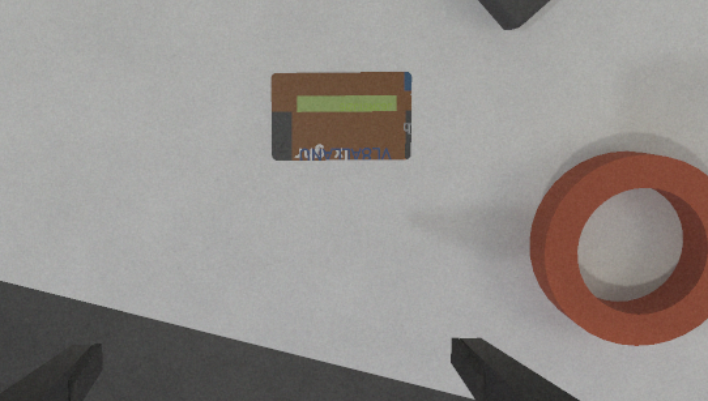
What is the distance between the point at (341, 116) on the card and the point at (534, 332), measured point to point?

Around 0.185 metres

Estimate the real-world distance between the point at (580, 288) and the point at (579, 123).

Around 0.099 metres

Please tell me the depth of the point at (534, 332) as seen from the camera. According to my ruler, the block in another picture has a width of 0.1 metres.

Around 0.428 metres

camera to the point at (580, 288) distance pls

Around 0.4 metres

